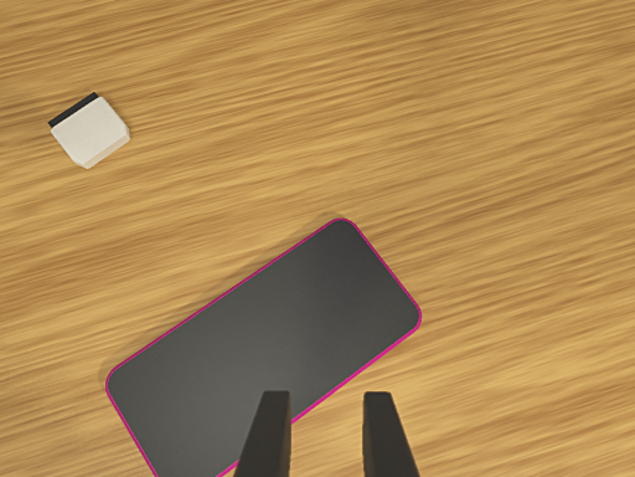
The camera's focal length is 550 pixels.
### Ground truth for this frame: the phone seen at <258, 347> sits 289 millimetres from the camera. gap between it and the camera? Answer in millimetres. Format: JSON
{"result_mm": 289}

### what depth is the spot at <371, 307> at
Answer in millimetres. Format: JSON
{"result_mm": 296}

